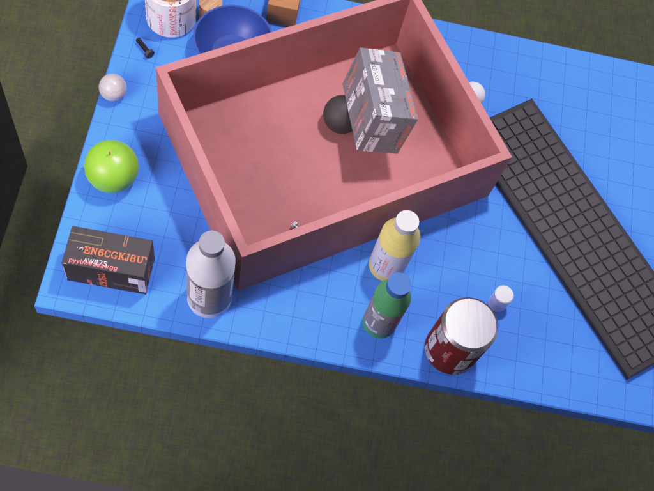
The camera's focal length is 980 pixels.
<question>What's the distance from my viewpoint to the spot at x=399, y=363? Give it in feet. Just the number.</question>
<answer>4.4</answer>
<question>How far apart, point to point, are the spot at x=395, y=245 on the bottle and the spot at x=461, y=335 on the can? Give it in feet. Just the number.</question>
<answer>0.5</answer>
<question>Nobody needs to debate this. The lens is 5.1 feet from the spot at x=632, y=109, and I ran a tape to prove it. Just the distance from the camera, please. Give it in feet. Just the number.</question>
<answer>5.1</answer>
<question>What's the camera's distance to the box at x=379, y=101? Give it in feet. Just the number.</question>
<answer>4.4</answer>
